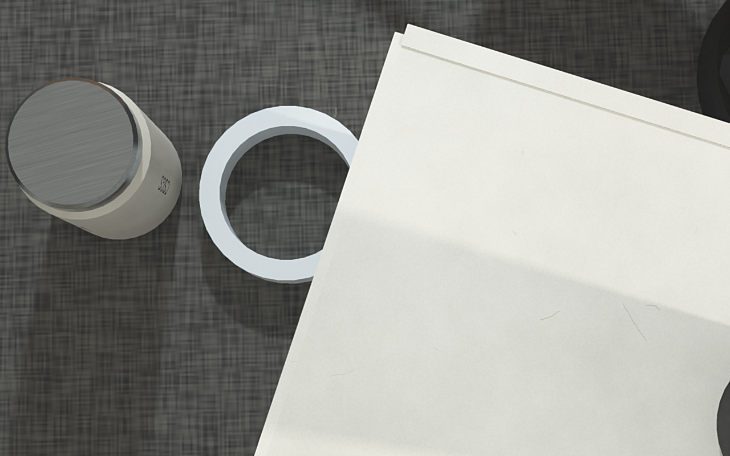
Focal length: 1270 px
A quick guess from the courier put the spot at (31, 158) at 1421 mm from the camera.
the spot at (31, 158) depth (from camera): 623 mm.
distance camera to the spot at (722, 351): 442 mm.
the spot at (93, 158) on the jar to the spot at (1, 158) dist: 145 mm.
